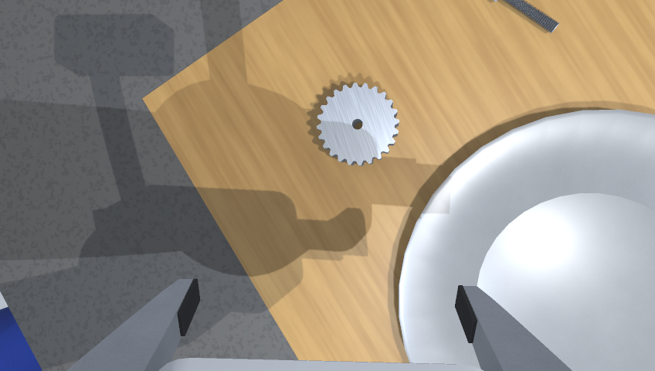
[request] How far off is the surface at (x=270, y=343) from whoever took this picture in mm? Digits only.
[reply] 328
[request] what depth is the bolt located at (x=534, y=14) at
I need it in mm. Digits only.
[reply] 287
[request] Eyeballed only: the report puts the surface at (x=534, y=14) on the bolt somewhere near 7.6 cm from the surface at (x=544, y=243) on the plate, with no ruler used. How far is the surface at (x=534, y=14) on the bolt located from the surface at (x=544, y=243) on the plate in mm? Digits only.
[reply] 150
